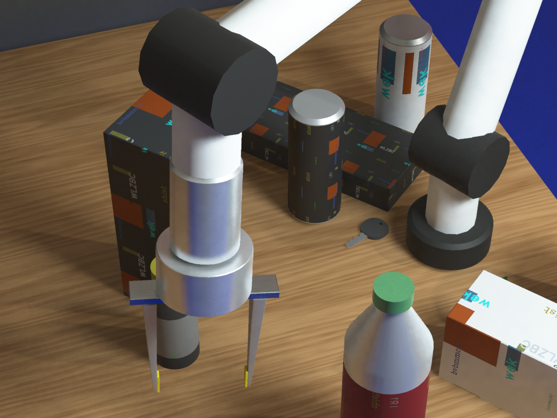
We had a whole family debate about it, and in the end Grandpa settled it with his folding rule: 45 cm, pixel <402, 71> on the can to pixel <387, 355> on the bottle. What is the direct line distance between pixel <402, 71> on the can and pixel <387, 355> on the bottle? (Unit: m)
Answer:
0.45 m
